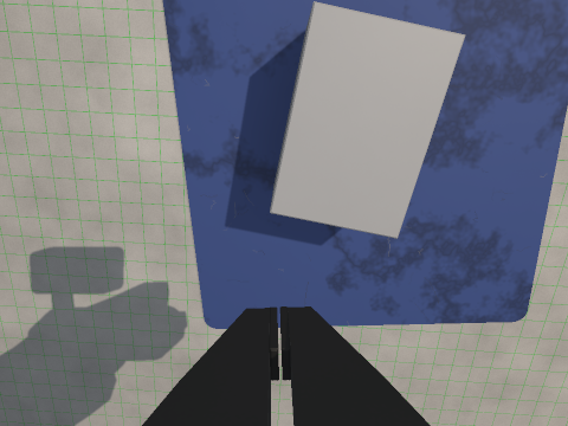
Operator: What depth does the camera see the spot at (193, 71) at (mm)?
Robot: 228
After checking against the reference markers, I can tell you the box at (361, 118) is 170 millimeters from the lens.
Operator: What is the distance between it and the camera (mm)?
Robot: 170
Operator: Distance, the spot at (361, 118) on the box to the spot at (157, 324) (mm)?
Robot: 228
